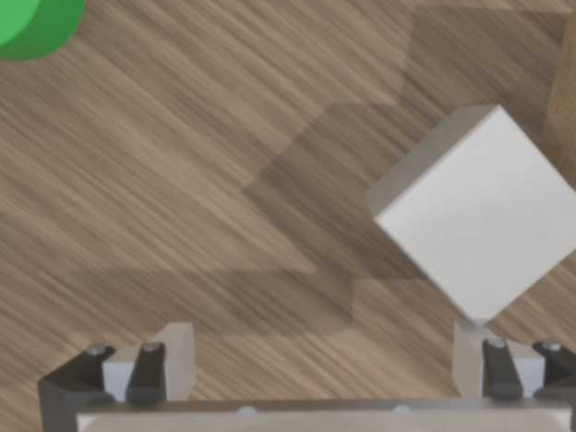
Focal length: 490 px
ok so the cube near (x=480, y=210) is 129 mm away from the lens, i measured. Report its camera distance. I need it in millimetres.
129 mm
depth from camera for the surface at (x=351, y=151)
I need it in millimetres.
173 mm
